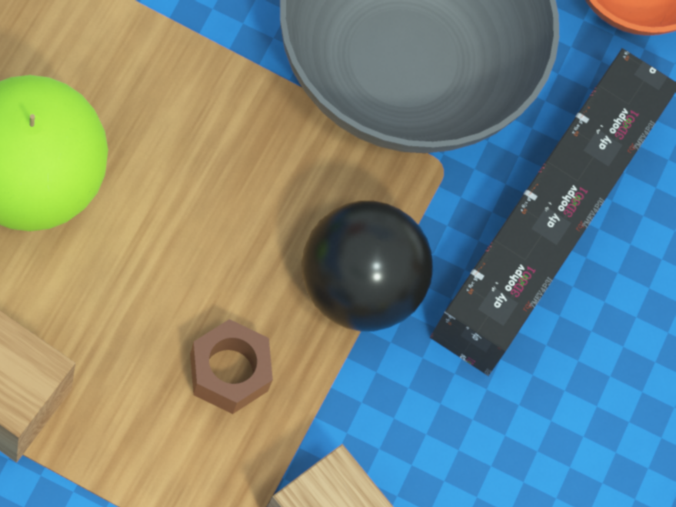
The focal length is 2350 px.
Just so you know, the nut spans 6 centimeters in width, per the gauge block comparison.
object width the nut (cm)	6
